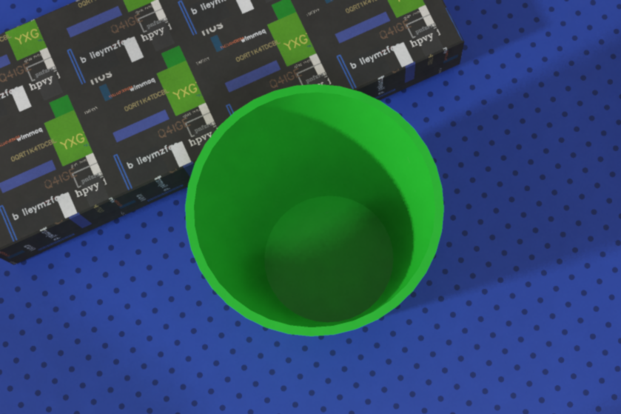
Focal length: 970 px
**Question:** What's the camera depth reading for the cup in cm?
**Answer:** 43

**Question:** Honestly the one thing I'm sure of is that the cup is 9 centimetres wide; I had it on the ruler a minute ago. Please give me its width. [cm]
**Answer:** 9

